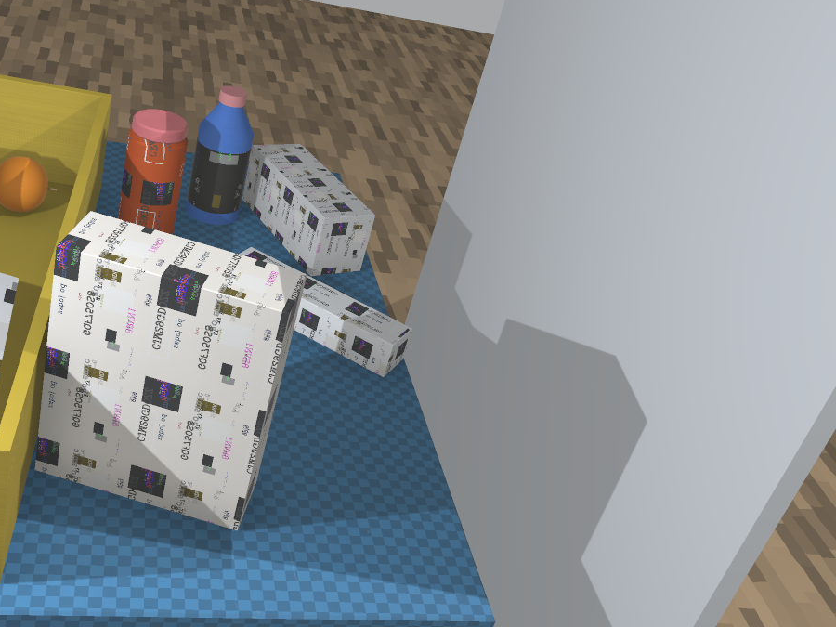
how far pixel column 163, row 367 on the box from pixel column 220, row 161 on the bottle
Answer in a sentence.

I get 18.4 in.

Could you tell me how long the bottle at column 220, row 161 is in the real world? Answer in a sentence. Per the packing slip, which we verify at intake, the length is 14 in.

It's 14 in.

